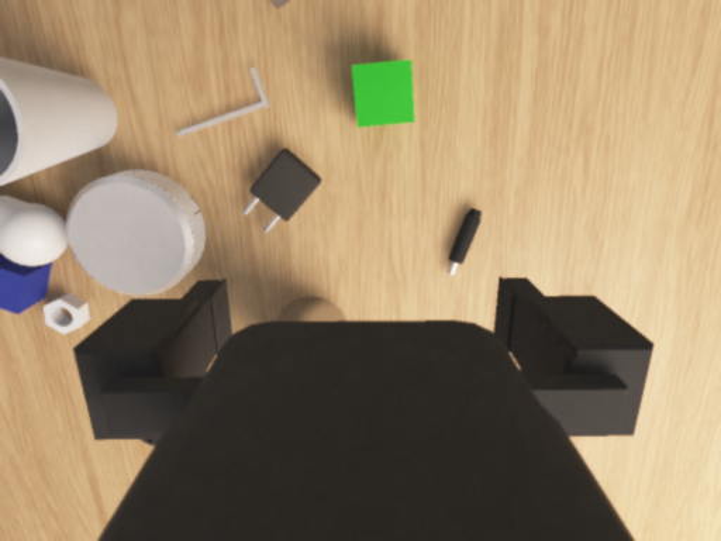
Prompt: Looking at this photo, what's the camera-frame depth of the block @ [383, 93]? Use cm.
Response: about 28 centimetres

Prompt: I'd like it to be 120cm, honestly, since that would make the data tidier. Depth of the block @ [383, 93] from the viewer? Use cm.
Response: about 28 centimetres

